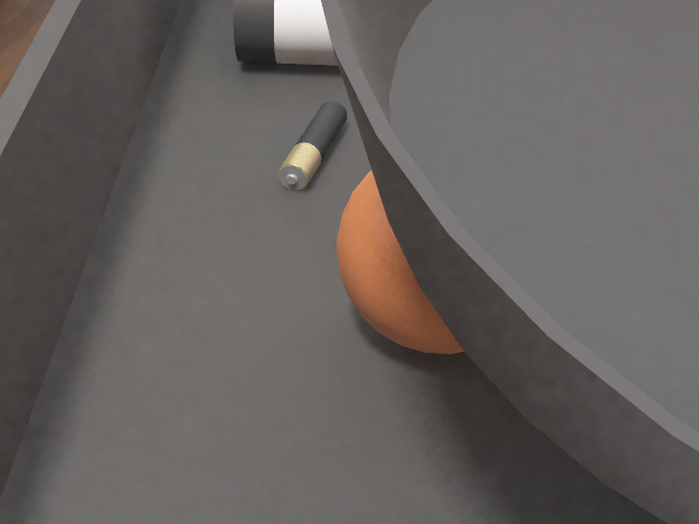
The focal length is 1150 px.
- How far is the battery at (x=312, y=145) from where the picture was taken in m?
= 0.386
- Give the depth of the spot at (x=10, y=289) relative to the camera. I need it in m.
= 0.276
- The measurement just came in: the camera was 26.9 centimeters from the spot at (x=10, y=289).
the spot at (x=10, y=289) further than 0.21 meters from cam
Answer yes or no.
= yes
